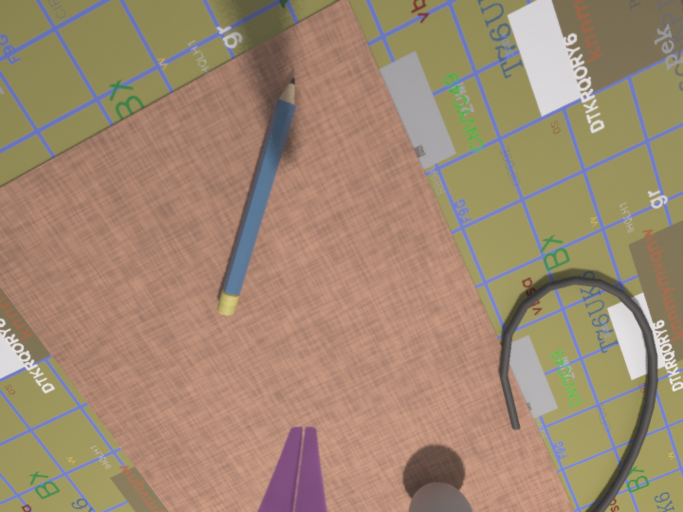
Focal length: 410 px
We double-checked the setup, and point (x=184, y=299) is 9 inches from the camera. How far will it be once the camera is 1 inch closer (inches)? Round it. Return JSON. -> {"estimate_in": 8}
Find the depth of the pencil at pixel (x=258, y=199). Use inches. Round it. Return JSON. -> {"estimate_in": 8}
